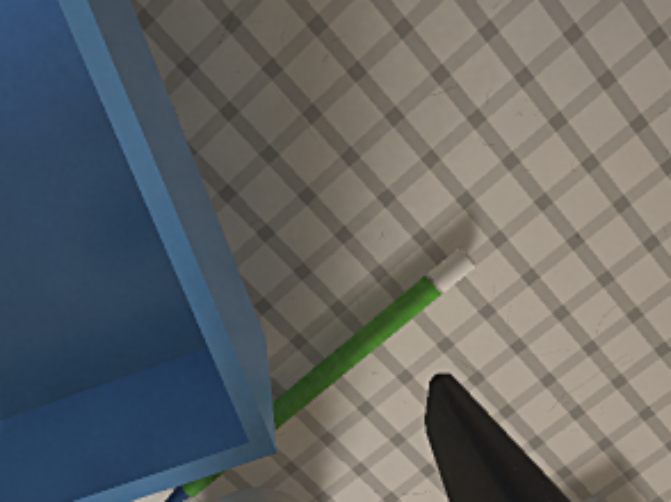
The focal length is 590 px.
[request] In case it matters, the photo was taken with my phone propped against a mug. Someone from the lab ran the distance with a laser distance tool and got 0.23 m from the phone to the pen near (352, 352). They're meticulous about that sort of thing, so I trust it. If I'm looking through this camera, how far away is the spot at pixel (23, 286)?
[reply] Seen from the camera, the spot at pixel (23, 286) lies at a depth of 0.208 m.
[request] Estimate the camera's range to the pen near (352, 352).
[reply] Relative to the camera, the pen near (352, 352) sits at a depth of 0.23 m.
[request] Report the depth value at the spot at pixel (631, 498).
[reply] The camera sees the spot at pixel (631, 498) at a depth of 0.28 m.
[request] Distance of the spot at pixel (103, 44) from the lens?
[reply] Relative to the camera, the spot at pixel (103, 44) sits at a depth of 0.126 m.
